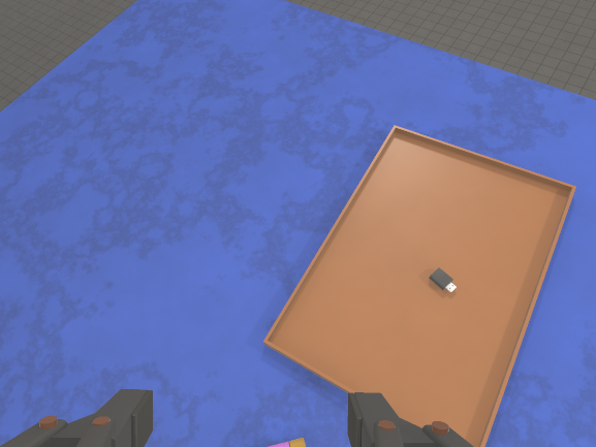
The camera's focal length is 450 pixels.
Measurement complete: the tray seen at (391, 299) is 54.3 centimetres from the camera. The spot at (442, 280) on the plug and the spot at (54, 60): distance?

Around 226.5 centimetres

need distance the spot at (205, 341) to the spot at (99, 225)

Around 24.5 centimetres

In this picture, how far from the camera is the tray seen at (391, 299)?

54.3 centimetres

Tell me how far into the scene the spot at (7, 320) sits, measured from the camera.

Around 57.5 centimetres

